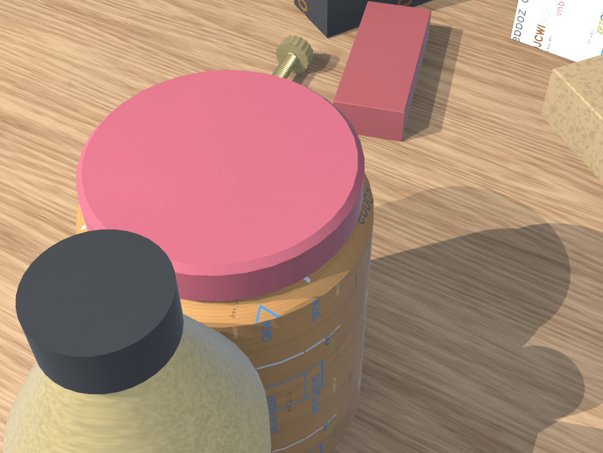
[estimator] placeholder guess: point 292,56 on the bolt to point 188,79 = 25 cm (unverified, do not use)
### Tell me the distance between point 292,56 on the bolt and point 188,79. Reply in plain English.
That's roughly 19.5 cm.

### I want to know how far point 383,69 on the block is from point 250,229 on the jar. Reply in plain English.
About 23.2 cm apart.

